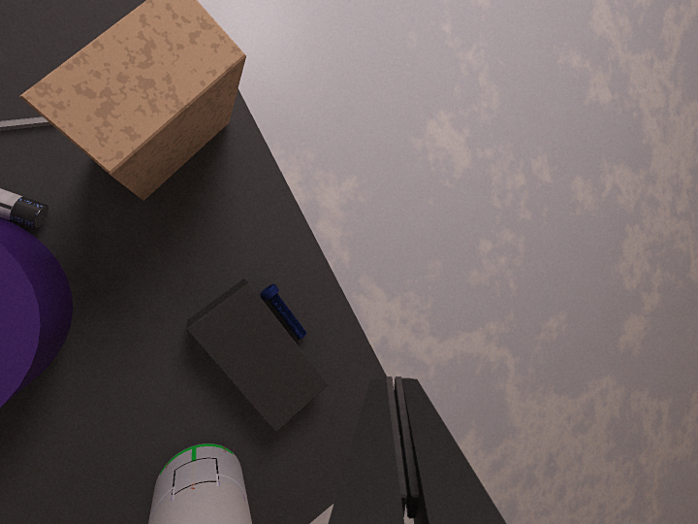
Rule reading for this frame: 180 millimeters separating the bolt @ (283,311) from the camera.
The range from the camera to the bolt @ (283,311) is 180 millimeters.
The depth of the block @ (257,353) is 163 millimeters.
